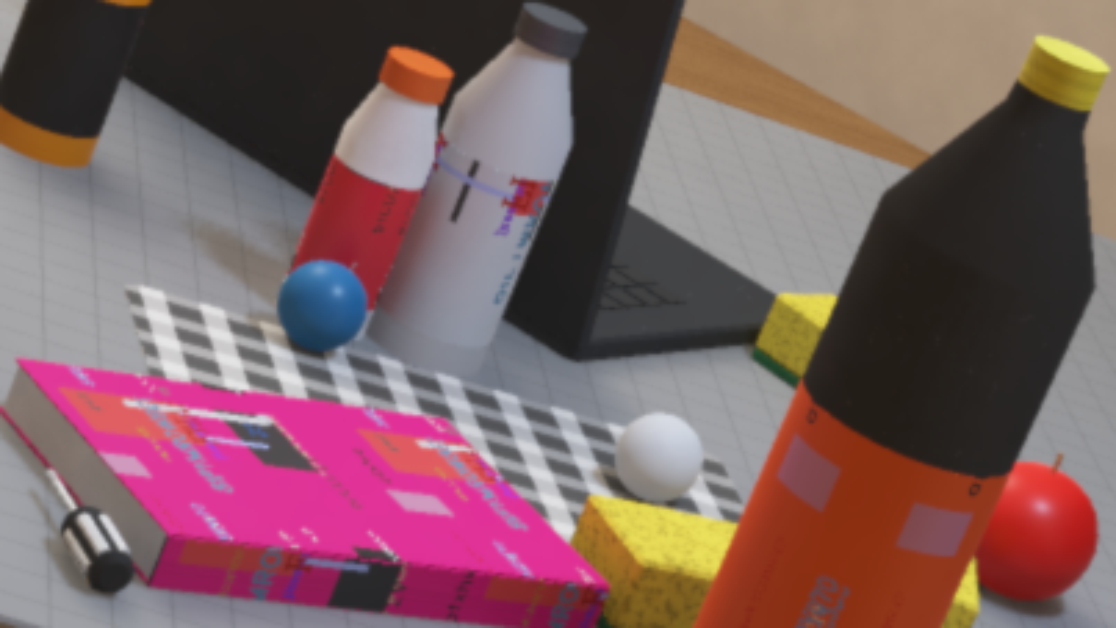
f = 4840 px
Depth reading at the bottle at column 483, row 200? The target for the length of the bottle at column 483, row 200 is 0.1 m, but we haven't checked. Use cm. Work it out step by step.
Real size ≈ 17.1 cm
Edges: (416, 362), (558, 8)
Size in pixels = √((558 − 416)² + (362 − 8)²) = 381 px
Depth = focal length × real size ÷ size in pixels = 4840 × 17.1 ÷ 381 = 217.2 cm
